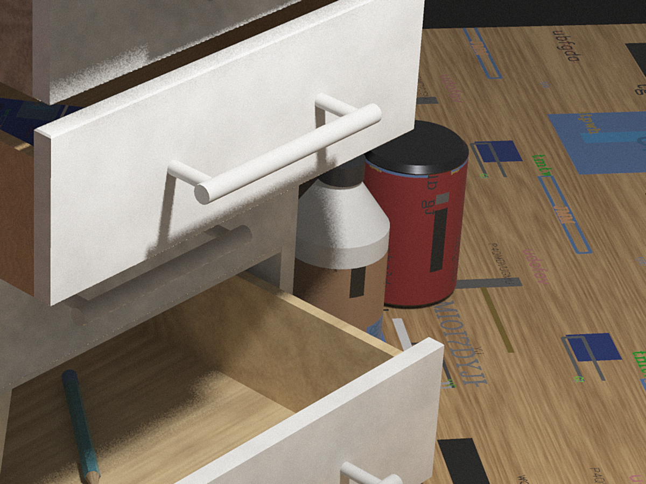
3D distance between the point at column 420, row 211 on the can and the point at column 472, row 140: 0.27 m.
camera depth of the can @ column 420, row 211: 1.71 m.
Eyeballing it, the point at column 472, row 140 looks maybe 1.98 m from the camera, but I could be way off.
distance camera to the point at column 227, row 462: 1.39 m.
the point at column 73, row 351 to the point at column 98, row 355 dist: 0.18 m.
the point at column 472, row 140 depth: 1.97 m.
